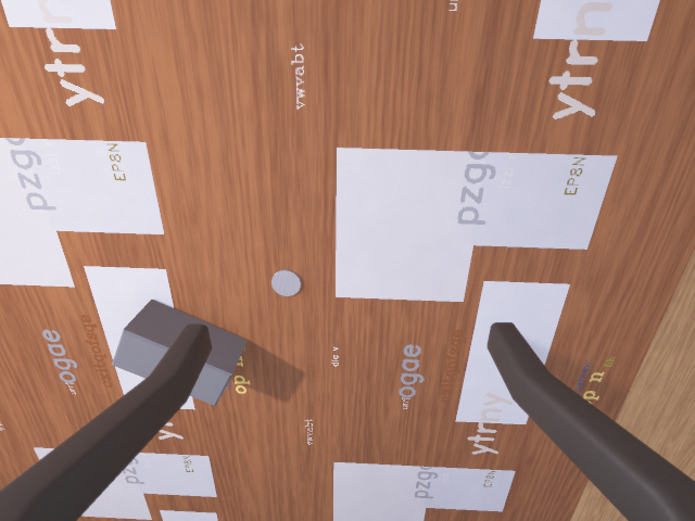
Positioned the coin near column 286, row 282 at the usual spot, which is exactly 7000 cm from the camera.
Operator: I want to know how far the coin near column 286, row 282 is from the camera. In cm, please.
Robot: Roughly 26.5 cm. The 7000 cm figure must have the wrong number or unit.
